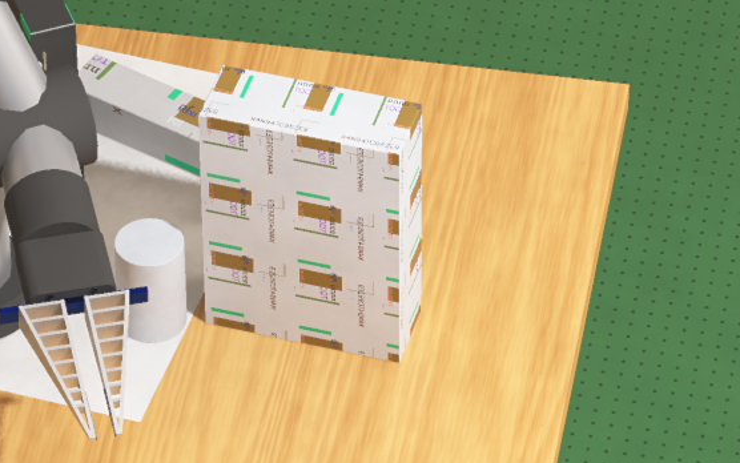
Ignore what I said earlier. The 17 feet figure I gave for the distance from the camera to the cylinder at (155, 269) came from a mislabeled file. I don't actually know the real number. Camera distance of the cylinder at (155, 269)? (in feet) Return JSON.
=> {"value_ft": 13.5}
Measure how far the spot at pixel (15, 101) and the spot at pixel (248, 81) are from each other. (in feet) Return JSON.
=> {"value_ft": 0.6}
